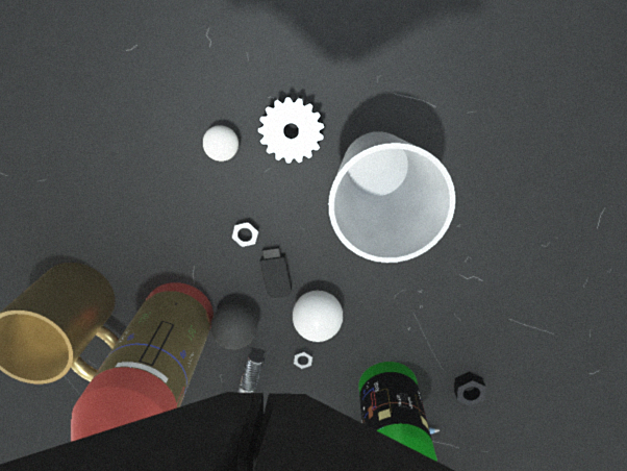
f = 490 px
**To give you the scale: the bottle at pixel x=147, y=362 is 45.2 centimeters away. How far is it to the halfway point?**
22.6 centimeters

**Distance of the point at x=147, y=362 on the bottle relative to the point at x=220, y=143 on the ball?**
22 centimeters

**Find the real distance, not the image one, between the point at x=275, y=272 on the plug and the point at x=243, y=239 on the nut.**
5.4 centimeters

